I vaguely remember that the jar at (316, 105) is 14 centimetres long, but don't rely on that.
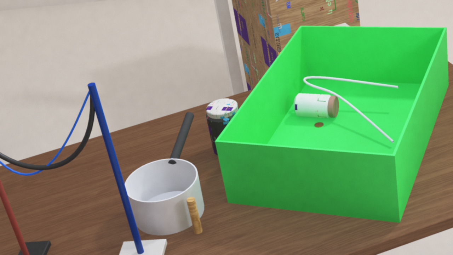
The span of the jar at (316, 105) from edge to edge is 6 centimetres.
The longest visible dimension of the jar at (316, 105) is 12 centimetres.
